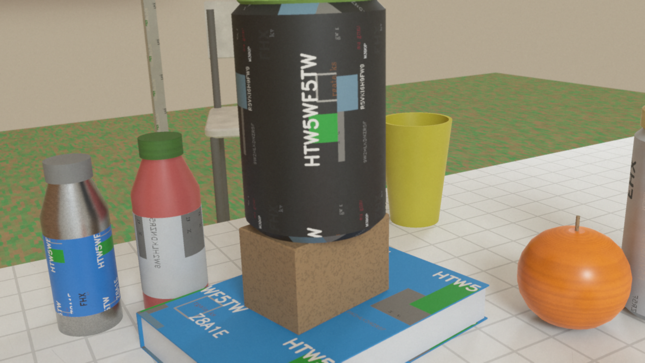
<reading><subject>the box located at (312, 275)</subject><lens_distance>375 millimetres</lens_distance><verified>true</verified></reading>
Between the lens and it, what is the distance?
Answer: 375 millimetres
